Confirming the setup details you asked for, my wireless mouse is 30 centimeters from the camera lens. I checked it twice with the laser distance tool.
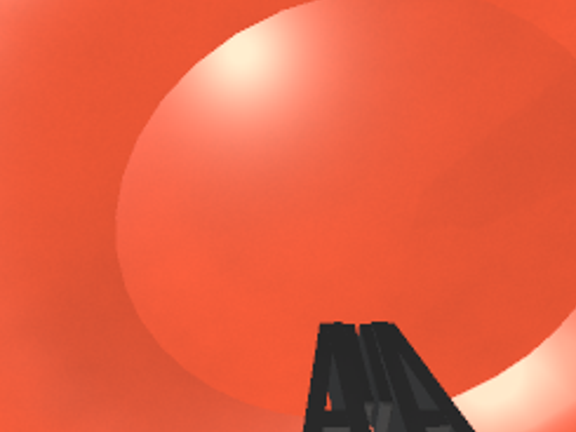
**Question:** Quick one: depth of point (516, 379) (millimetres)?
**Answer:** It's 175 mm away.

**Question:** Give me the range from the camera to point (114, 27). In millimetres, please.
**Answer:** I'd say 109 mm.

